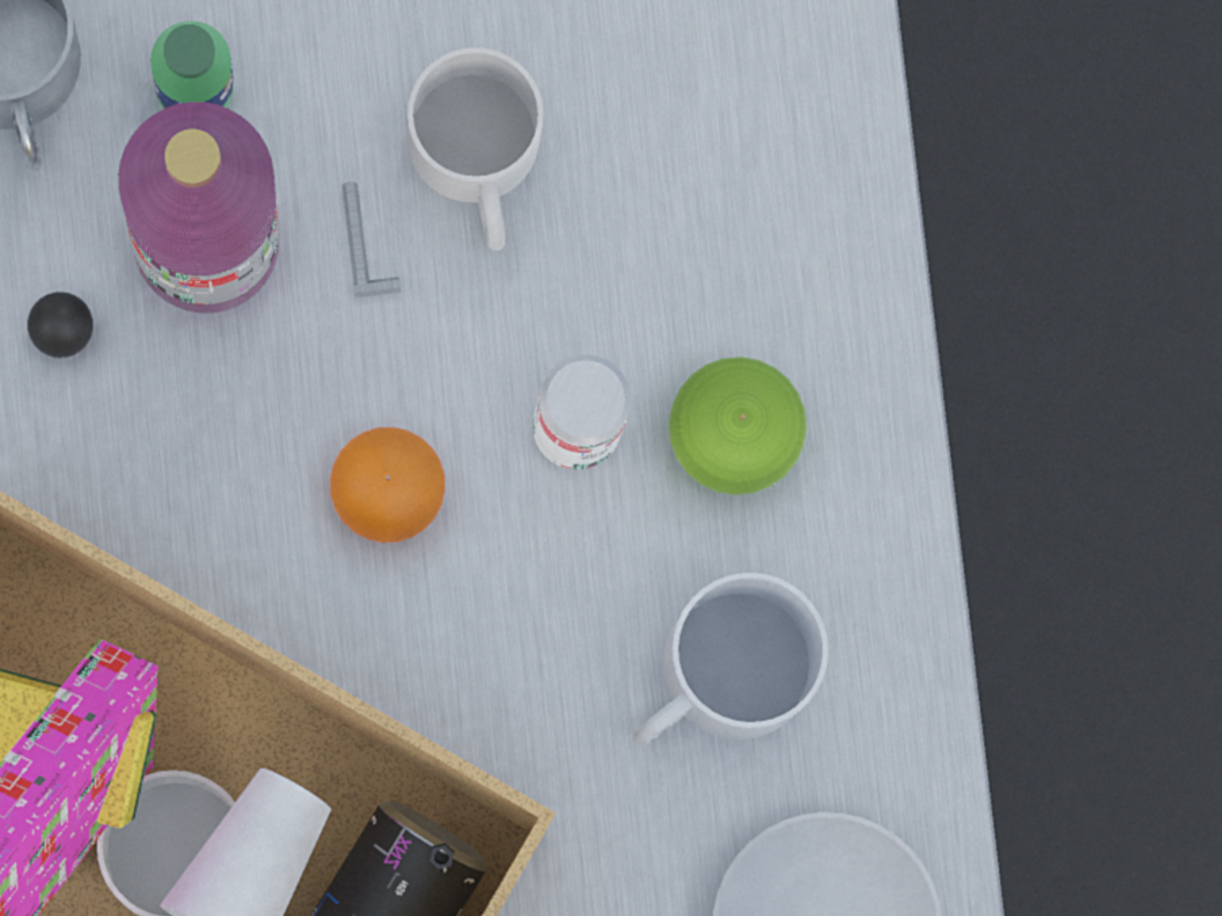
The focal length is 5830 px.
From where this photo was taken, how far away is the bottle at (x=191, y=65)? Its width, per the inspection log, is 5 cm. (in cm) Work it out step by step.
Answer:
True span = 5.0 cm (your figure)
Opposite edges: (150, 64), (230, 63)
Span in the image = √((230 − 150)² + (64 − 63)²) = 80 px
Depth = focal length × true span / span in the image = 5830 × 5.0 / 80 = 364.4 cm
